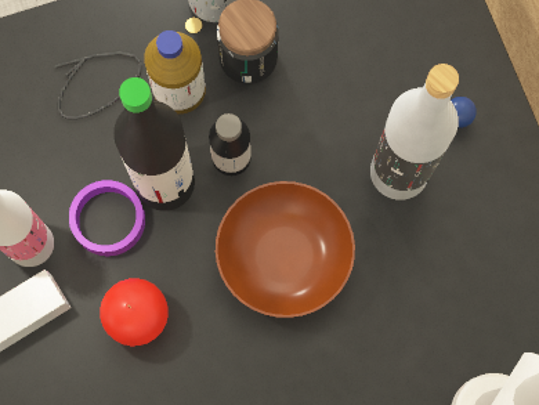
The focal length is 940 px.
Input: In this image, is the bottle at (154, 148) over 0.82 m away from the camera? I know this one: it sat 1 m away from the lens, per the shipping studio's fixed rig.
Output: yes
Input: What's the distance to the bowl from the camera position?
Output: 1.19 m
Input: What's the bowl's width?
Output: 0.17 m
